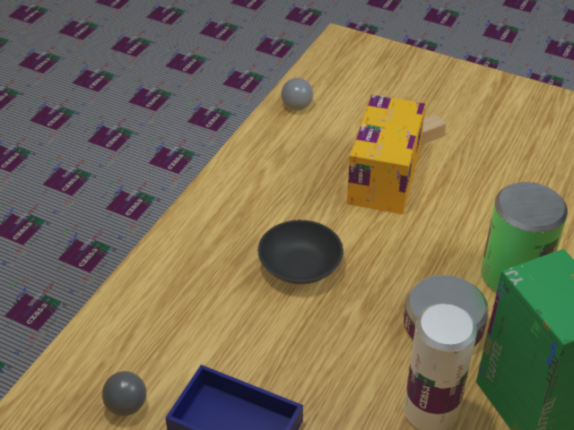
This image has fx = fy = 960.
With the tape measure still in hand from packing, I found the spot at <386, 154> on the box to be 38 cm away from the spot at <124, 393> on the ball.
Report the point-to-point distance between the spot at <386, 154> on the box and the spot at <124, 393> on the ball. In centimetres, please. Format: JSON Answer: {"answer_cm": 38}
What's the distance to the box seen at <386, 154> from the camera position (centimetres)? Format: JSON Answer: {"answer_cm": 102.8}
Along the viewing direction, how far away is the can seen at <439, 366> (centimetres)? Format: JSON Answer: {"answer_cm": 79.2}
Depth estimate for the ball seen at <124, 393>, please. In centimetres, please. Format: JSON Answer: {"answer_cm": 85}
